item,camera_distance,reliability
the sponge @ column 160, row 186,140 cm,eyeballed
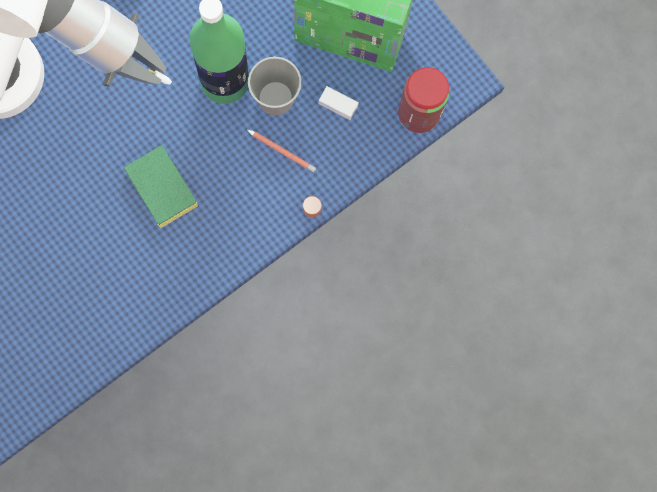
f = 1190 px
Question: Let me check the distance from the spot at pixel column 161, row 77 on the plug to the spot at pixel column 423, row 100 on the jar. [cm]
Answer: 38

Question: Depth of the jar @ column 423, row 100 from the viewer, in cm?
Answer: 171

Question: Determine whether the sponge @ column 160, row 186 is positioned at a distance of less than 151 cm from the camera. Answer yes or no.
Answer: No.

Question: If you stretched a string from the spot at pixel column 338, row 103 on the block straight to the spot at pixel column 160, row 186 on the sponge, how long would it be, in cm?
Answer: 30

